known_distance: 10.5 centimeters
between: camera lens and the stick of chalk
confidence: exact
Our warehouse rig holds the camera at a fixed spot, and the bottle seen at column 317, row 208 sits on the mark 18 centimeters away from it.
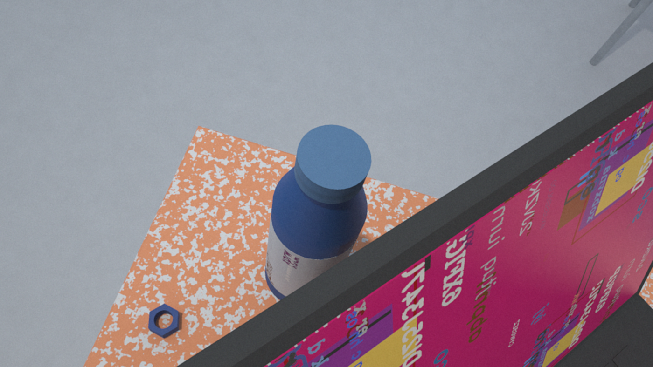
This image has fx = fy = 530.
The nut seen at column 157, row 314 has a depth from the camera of 25 centimeters.
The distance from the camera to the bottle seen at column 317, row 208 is 18 centimeters.
